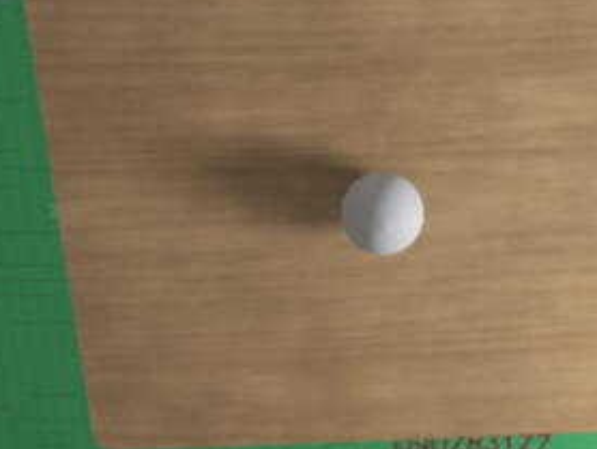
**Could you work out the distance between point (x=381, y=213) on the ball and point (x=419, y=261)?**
5.9 centimetres

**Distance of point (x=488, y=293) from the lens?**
35.7 centimetres

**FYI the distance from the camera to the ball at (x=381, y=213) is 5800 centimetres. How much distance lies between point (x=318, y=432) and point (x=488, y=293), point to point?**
12.5 centimetres

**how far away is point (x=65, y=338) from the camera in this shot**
37.8 centimetres

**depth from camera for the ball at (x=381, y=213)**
That 5800 centimetres doesn't fit this picture. I'd estimate 30.7 centimetres.

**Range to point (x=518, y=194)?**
34 centimetres

